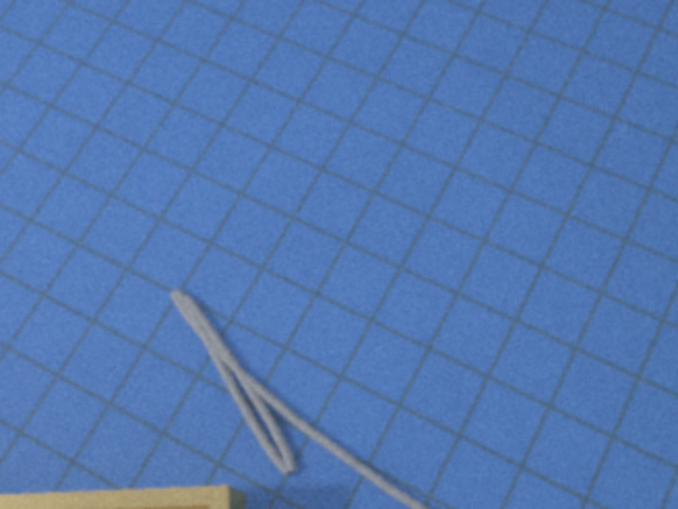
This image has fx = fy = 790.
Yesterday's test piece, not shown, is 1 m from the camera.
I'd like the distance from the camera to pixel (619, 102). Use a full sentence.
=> In camera coordinates, pixel (619, 102) has a depth of 0.386 m.
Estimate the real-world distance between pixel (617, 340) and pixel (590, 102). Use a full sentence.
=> As the crow flies, pixel (617, 340) to pixel (590, 102) is 0.122 m.
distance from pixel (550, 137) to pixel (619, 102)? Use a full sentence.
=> Going straight from pixel (550, 137) to pixel (619, 102) covers 0.039 m.
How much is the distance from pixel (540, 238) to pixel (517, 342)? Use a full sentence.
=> The segment joining pixel (540, 238) and pixel (517, 342) has a length of 0.052 m.
